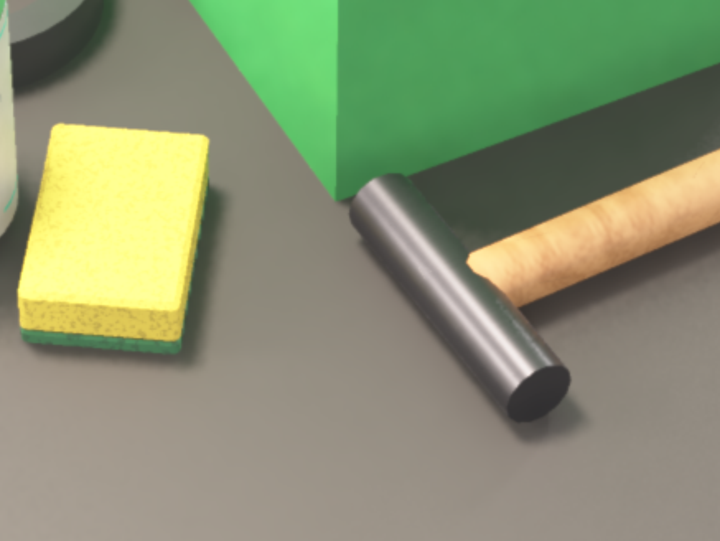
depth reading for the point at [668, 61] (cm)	178
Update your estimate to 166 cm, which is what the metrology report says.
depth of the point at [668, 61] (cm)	166
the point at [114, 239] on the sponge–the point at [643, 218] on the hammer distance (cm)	18
